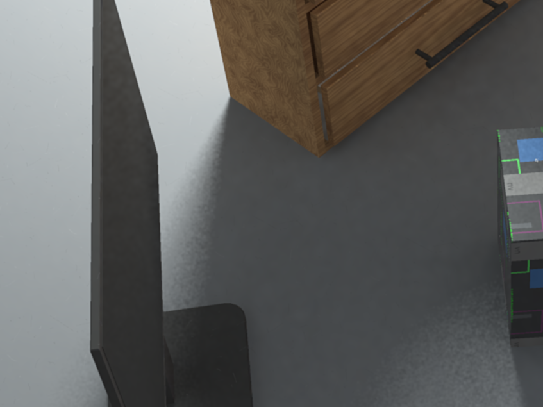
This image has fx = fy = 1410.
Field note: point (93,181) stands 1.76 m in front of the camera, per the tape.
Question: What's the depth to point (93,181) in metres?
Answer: 1.76 m

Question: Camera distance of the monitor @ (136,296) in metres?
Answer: 1.91 m

